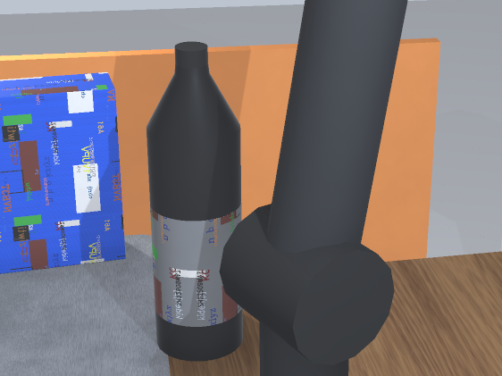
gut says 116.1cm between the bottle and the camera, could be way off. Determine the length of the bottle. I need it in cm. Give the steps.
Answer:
Distance ≈ 108.5 cm
Edge pixels: (189, 42), (202, 360)
Size in pixels = √((202 - 189)² + (360 - 42)²) = 318 px
Focal length ≈ 1140 px
Real size = distance × size in pixels / focal length = 108.5 × 318 / 1140 = 30.3 cm
